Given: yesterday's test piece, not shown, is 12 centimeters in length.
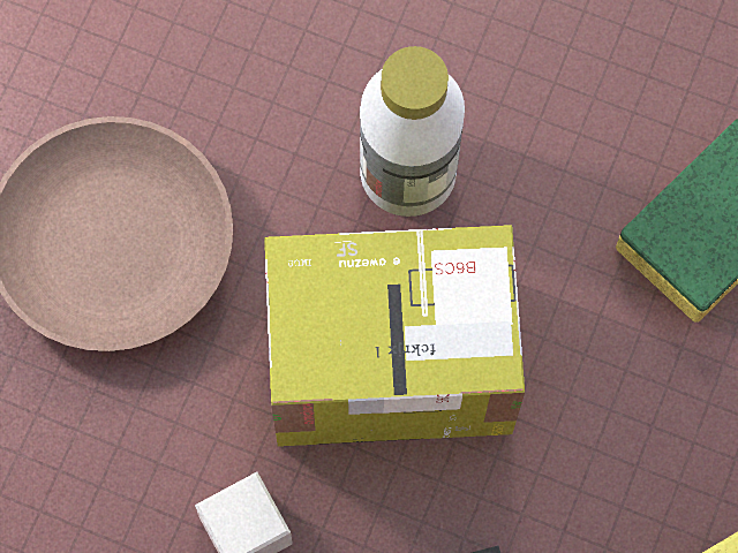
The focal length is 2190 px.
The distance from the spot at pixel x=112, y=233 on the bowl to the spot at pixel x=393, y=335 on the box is 17 centimeters.
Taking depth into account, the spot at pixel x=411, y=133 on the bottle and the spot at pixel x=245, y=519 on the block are 19 centimeters apart.
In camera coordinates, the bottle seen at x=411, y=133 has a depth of 99 centimeters.
